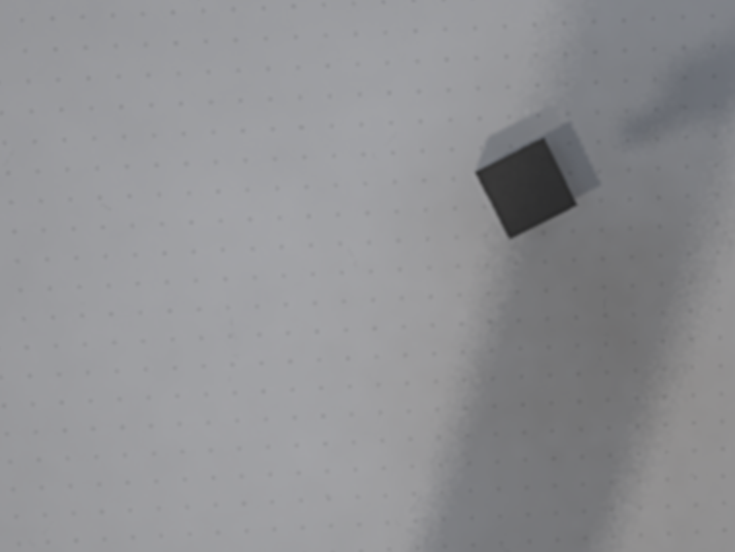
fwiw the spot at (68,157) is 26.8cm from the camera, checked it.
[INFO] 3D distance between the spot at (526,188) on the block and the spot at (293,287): 8.3cm
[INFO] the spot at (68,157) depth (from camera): 26.8cm
